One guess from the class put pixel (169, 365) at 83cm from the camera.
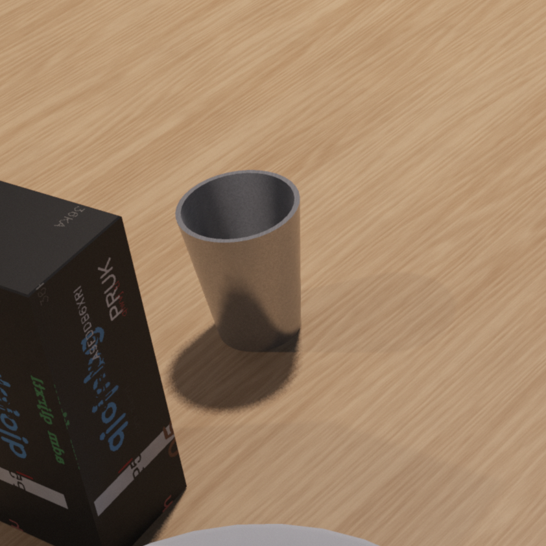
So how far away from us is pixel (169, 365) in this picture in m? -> 0.874
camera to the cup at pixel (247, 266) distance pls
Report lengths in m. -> 0.827
